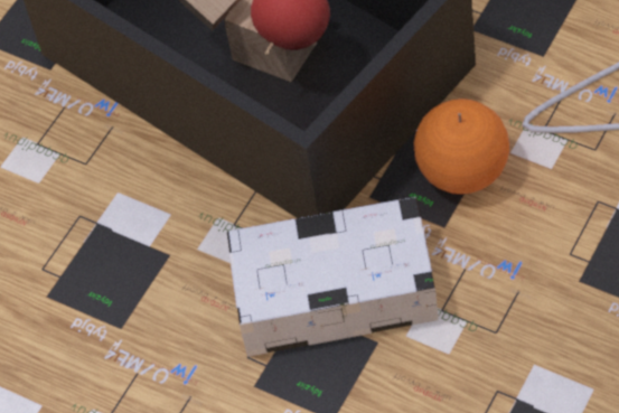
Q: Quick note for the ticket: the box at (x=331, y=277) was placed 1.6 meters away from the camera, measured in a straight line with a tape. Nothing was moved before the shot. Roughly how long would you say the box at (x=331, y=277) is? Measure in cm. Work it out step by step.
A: Distance from the camera = 160.0 cm (as stated)
Edge pixels: (235, 294), (428, 259)
Span in pixels = √((428 - 235)² + (294 - 259)²) = 196 px
Focal length ≈ 2090 px
Real span = distance from the camera · span in pixels / focal length = 160.0 · 196 / 2090 = 15.0 cm
